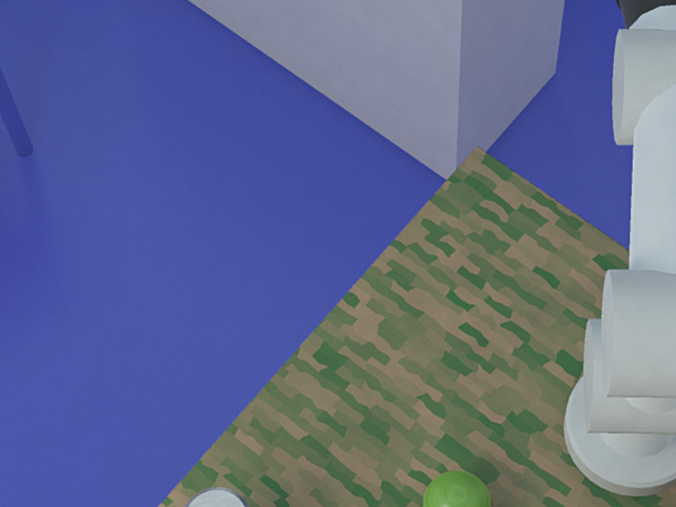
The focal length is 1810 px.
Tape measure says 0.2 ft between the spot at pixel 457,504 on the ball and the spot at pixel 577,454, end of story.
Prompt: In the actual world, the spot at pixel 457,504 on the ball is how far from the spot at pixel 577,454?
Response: 0.2 ft

